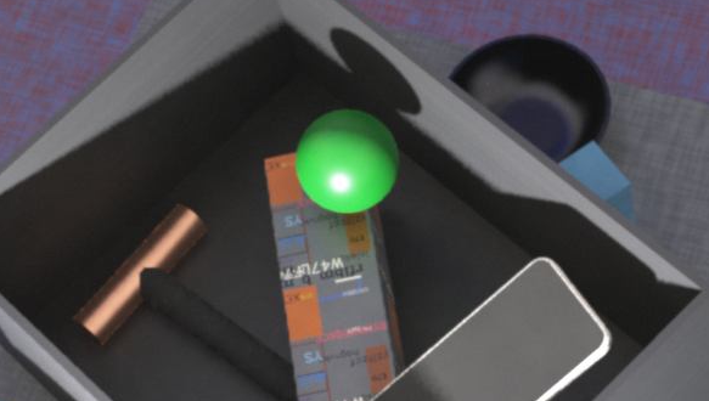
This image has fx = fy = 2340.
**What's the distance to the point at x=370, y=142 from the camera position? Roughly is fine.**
149 cm.

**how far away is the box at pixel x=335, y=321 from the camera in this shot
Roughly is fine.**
150 cm.

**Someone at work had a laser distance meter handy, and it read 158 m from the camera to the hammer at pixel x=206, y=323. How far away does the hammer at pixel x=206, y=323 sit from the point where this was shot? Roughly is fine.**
About 158 cm, going by the photo. Is 158 m a typo?

